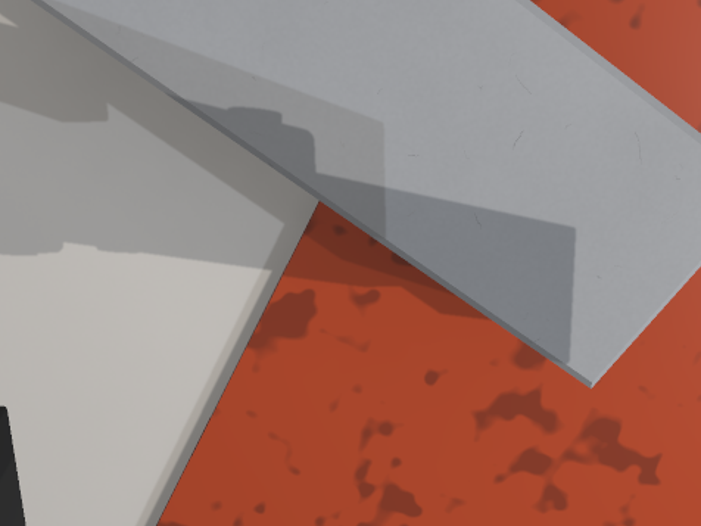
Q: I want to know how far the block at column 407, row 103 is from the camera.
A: 15.4 cm
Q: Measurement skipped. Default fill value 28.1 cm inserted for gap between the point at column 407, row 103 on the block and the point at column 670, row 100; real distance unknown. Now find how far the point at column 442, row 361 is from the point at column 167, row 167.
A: 6.6 cm
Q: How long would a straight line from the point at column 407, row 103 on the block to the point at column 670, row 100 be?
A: 5.7 cm
